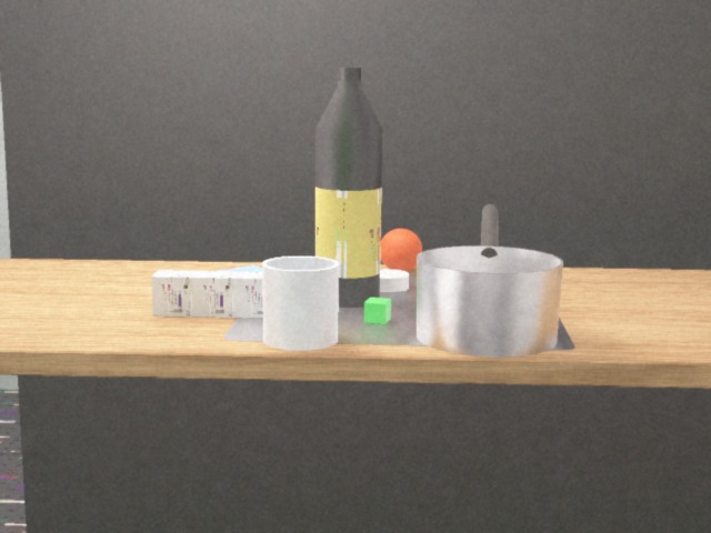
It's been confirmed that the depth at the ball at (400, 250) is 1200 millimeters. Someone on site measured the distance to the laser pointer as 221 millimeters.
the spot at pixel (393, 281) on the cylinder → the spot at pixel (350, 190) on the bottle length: 139 millimeters
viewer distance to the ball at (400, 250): 1200 millimeters
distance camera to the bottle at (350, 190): 1023 millimeters
